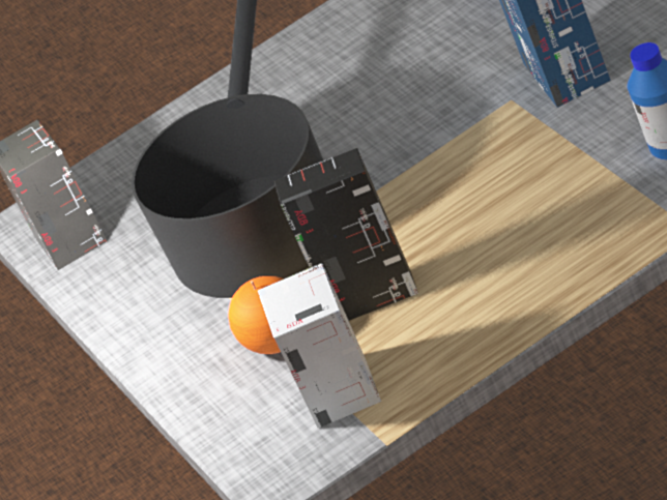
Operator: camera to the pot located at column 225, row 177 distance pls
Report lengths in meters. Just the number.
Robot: 3.41
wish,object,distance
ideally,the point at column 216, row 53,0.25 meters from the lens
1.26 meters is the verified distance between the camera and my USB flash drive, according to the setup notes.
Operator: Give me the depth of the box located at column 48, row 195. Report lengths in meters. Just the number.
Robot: 3.37
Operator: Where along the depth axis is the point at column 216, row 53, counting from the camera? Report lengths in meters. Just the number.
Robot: 4.73
